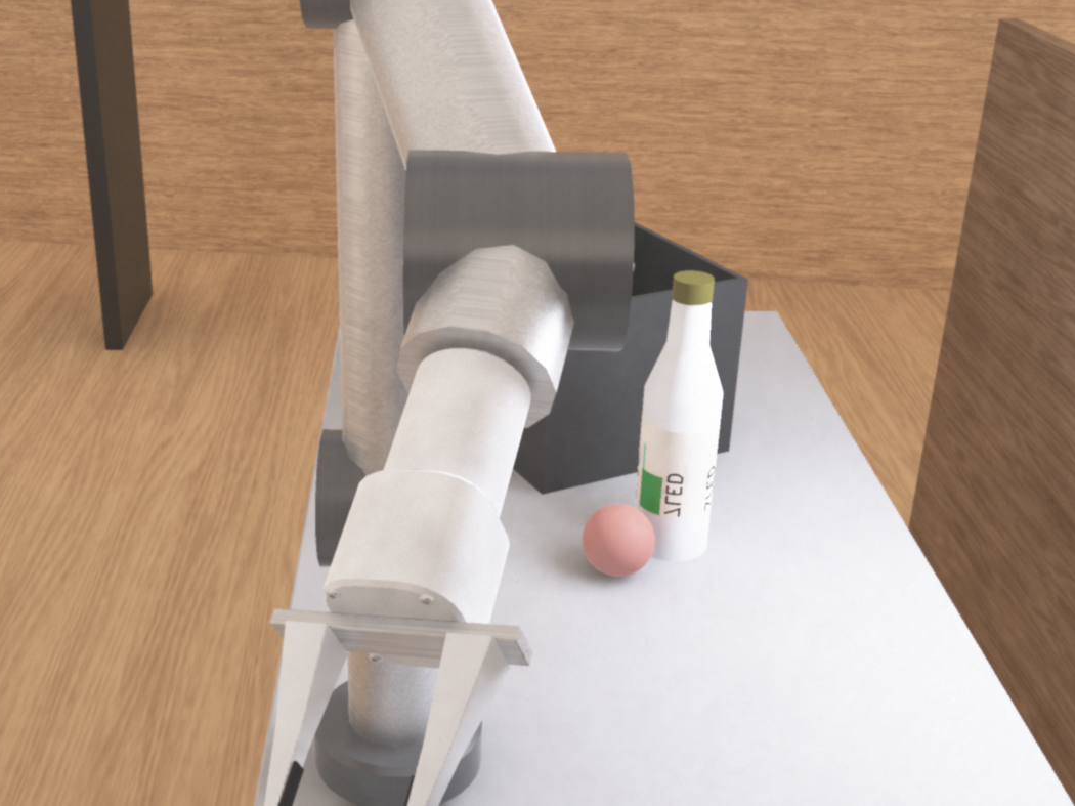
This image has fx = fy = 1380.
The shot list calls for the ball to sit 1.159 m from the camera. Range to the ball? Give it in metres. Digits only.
1.061
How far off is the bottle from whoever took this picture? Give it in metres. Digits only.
1.063
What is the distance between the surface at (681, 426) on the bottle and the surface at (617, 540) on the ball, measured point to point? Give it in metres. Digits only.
0.1
